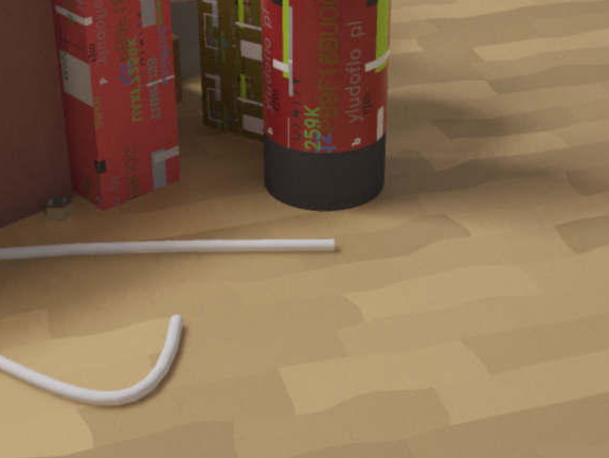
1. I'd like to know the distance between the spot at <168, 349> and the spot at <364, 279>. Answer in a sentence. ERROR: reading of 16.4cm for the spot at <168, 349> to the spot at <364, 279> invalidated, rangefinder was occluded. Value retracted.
The segment joining the spot at <168, 349> and the spot at <364, 279> has a length of 12.7cm.
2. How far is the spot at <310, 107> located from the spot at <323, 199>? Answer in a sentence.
The spot at <310, 107> and the spot at <323, 199> are 6.1cm apart.
